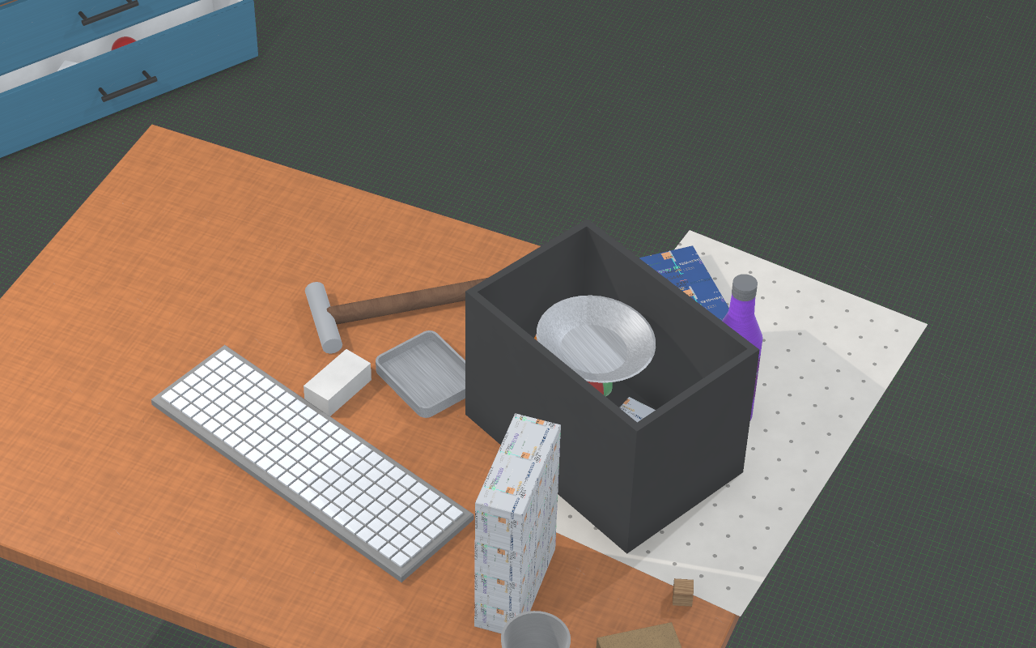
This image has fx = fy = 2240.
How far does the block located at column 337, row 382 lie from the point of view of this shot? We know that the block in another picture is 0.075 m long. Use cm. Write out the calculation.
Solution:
Physical size ≈ 9.0 cm
Edges: (312, 404), (363, 359)
Size in the image = √((363 - 312)² + (404 - 359)²) = 68 px
Distance = focal length · physical size / size in the image = 2240 · 9.0 / 68 = 296.5 cm
